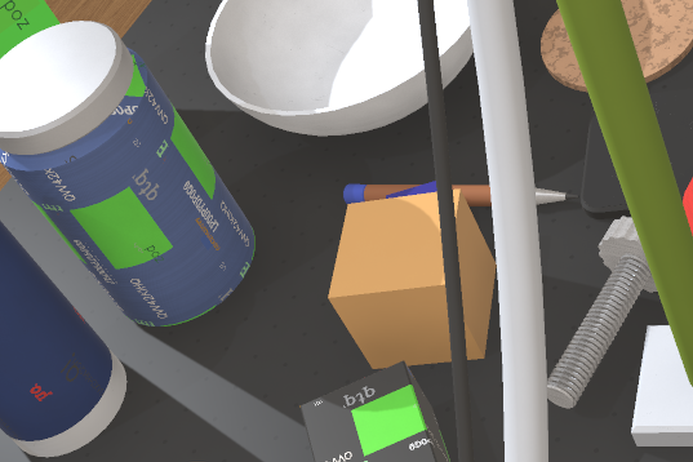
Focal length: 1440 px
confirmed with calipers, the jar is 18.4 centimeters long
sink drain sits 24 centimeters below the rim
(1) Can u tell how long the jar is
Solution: 18.4 centimeters
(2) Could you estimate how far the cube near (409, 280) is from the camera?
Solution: about 73.8 centimeters
